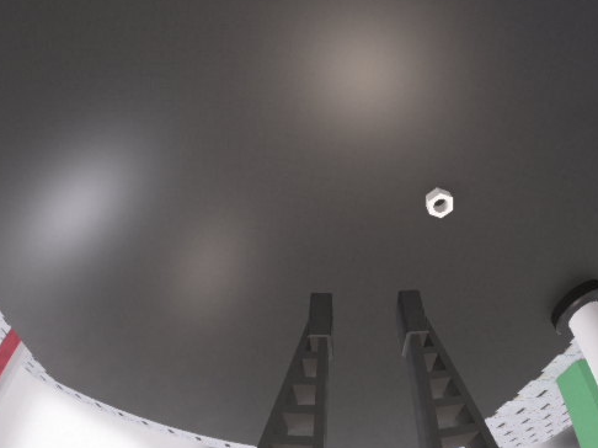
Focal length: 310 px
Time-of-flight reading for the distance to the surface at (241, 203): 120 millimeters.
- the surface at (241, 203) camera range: 120 millimeters
